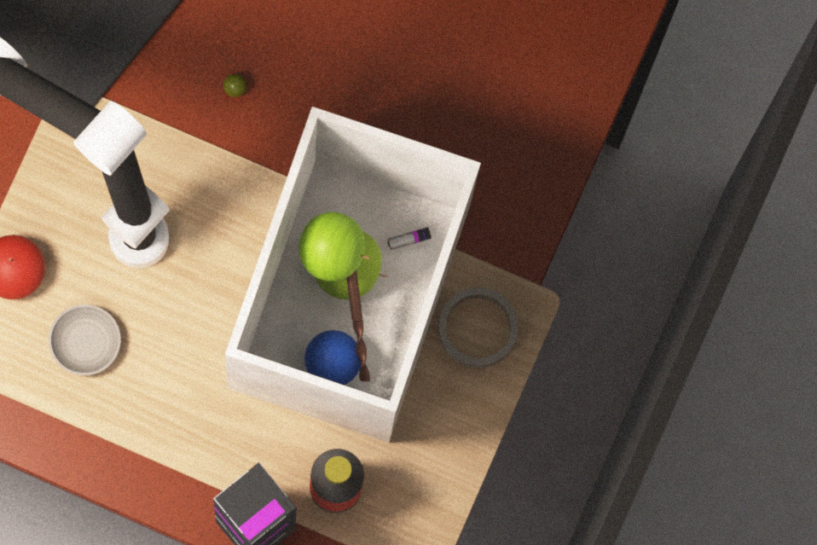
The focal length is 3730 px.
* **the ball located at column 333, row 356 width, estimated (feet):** 0.2
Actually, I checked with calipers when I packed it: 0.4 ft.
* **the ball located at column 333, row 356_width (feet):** 0.4
